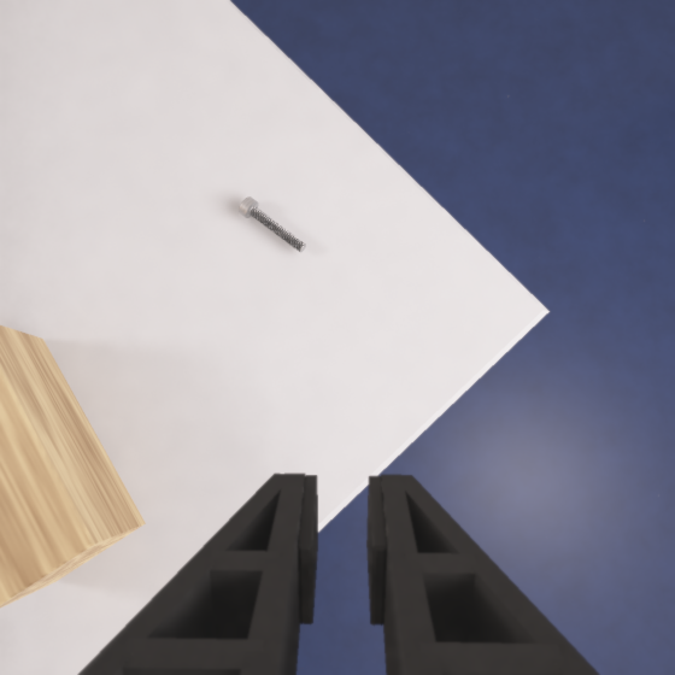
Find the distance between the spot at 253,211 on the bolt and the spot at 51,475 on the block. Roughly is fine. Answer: Approximately 11 centimeters.
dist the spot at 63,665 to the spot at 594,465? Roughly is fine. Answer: Approximately 104 centimeters.
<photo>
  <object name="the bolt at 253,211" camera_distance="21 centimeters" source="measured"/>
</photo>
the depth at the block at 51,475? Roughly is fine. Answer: Approximately 16 centimeters.
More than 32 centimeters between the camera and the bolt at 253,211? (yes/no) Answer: No.
